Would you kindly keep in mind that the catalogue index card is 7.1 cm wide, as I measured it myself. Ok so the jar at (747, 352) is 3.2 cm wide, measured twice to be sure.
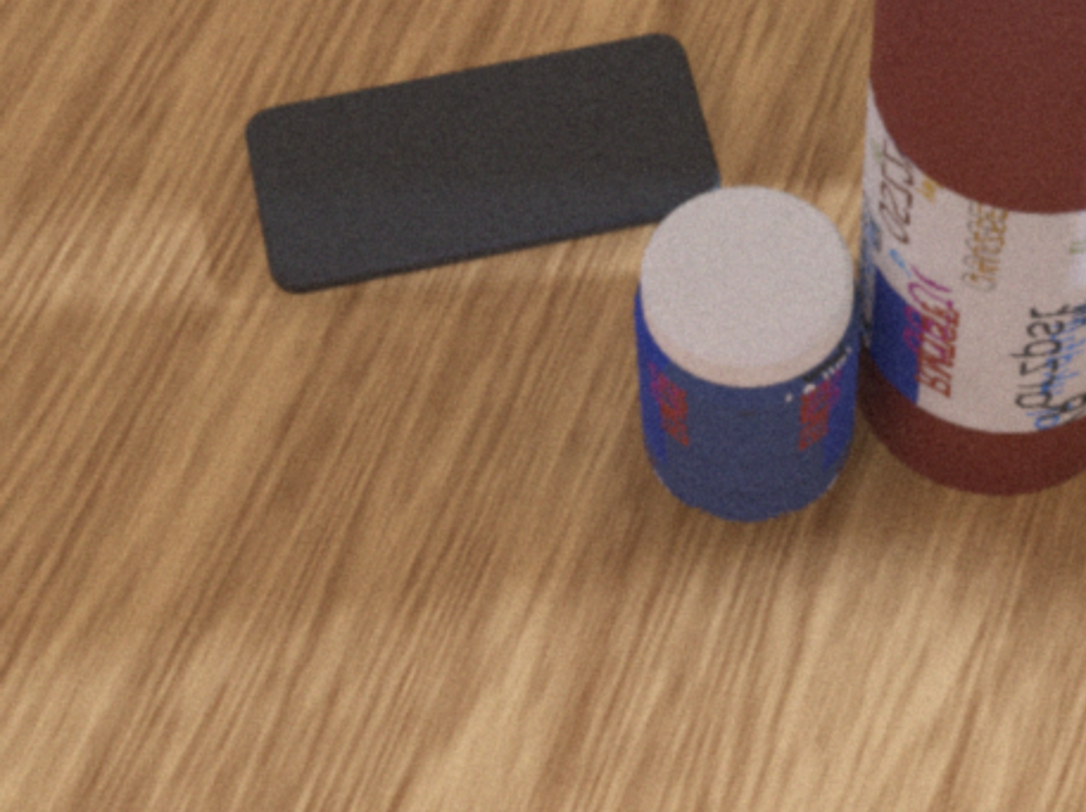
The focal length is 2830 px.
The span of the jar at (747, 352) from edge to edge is 3.2 cm.
